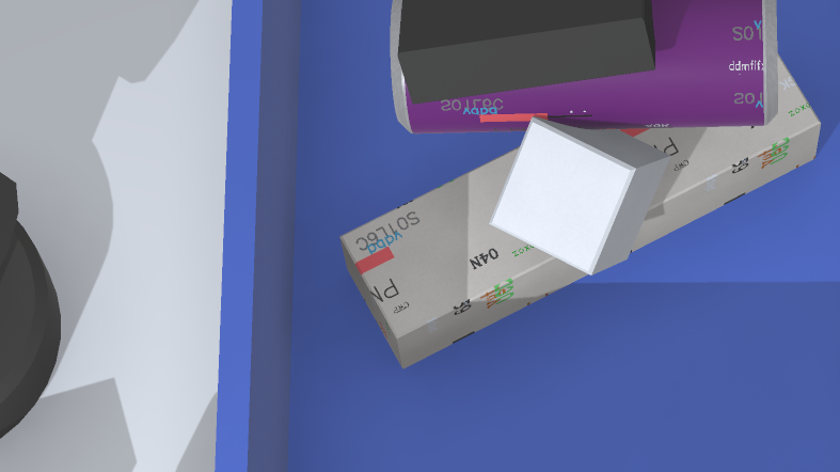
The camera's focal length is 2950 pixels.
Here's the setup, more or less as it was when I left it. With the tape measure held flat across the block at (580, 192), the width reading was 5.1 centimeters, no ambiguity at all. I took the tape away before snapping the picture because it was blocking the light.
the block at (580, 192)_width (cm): 5.1
